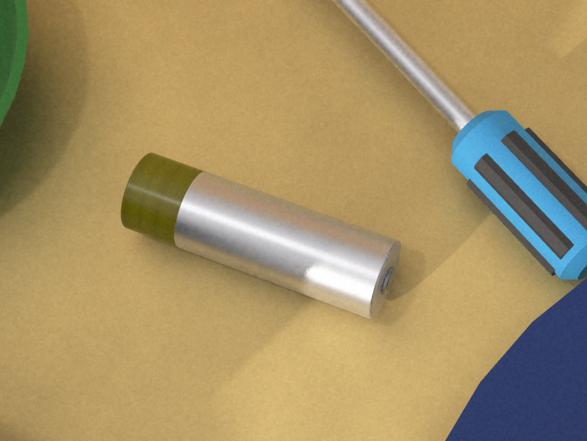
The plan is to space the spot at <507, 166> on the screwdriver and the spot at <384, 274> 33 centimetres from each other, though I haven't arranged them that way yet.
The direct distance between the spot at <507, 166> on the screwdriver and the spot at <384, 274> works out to 4 centimetres.
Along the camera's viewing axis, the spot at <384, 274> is 38.8 centimetres out.
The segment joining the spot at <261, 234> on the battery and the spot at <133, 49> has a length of 7.7 centimetres.
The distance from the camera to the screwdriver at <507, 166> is 38.8 centimetres.
